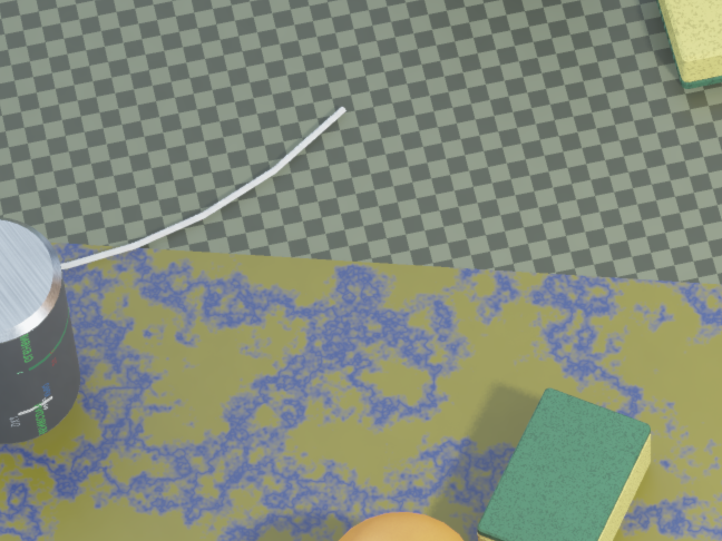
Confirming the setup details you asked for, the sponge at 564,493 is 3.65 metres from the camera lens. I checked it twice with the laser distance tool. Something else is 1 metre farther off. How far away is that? That would be 4.65 metres.
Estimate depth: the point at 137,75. 3.9 metres from the camera.
